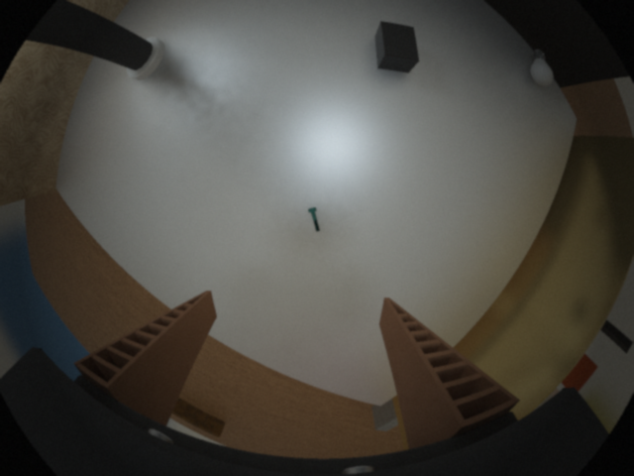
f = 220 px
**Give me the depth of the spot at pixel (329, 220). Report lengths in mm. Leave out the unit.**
305

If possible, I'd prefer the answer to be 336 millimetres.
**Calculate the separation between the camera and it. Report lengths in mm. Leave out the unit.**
305

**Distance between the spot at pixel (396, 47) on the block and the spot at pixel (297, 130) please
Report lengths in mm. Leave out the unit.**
179

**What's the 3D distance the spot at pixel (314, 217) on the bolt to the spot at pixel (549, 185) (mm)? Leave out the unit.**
495

